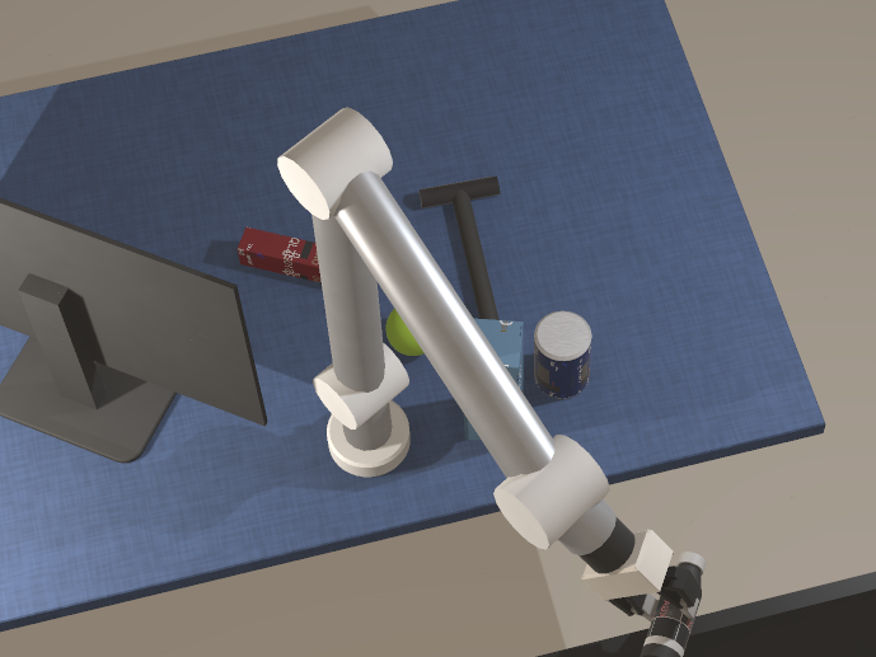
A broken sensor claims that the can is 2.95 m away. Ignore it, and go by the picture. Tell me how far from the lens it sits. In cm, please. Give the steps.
Physical size ≈ 7.2 cm
Edge pixels: (534, 355), (590, 355)
Size in the image = 590 - 534 = 56 px
Focal length ≈ 2120 px
Depth = focal length · physical size / size in the image = 2120 · 7.2 / 56 = 272.6 cm
